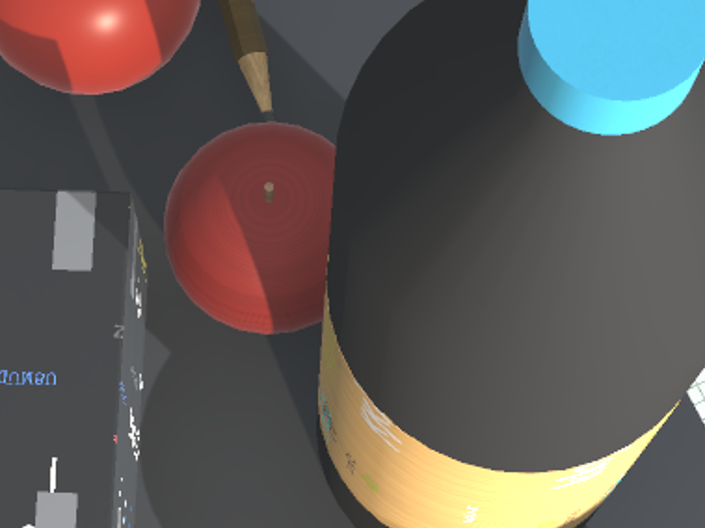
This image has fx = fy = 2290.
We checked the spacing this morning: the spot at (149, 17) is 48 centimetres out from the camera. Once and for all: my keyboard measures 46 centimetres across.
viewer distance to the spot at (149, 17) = 48 centimetres
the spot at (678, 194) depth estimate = 30 centimetres
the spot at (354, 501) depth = 46 centimetres
